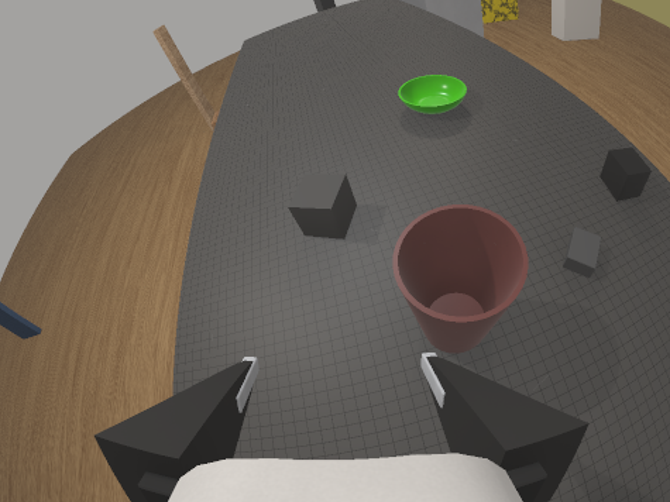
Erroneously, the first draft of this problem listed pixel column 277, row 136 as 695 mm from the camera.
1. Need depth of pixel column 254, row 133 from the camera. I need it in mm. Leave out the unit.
525
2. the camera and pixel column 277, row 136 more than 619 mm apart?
No.
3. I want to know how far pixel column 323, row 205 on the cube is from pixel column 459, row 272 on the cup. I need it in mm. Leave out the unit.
137
